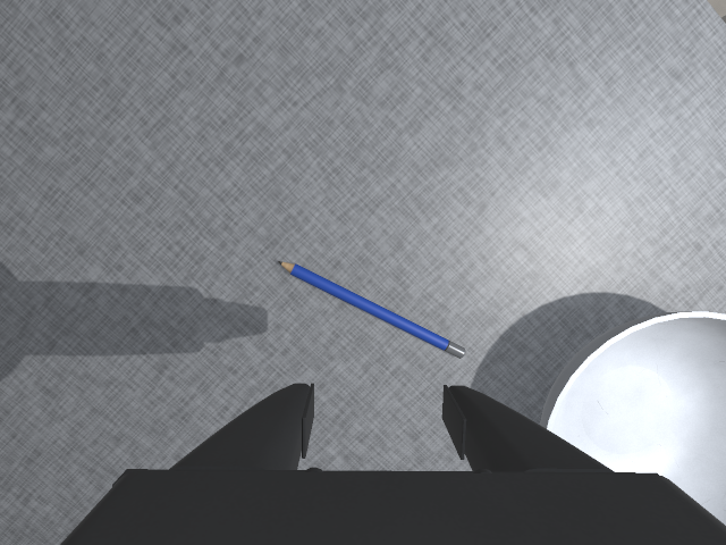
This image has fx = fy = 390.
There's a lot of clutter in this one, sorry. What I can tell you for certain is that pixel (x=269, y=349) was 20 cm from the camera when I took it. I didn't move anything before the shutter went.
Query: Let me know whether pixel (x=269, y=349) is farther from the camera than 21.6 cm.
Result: no
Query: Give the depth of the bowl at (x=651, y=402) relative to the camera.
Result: 20.5 cm
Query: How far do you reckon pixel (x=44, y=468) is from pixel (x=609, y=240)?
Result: 31.3 cm
